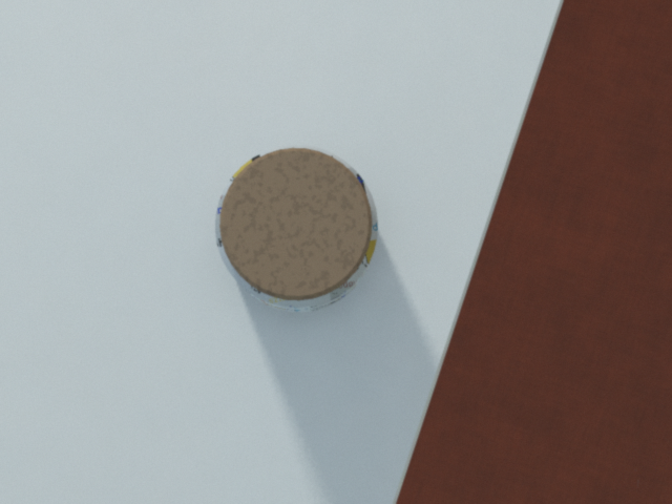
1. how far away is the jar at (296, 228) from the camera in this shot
~102.6 cm.
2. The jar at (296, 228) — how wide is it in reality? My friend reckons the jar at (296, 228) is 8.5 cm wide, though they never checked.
~8.7 cm.
